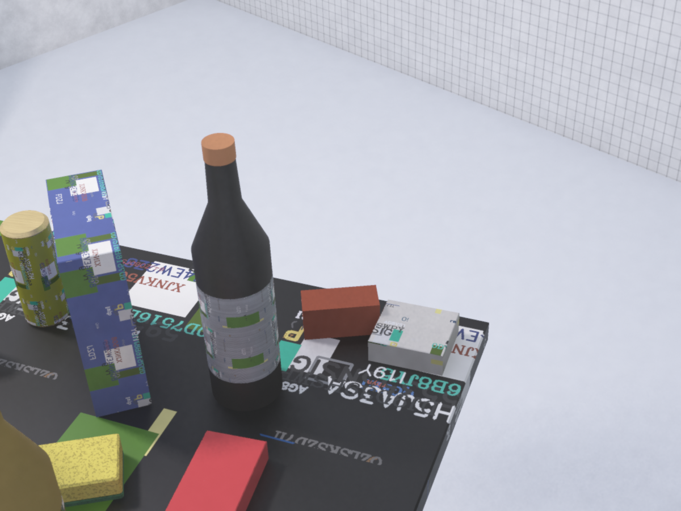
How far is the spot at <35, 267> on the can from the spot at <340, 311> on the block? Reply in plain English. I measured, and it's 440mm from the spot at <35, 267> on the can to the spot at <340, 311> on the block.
The distance from the spot at <35, 267> on the can to the spot at <340, 311> on the block is 440mm.

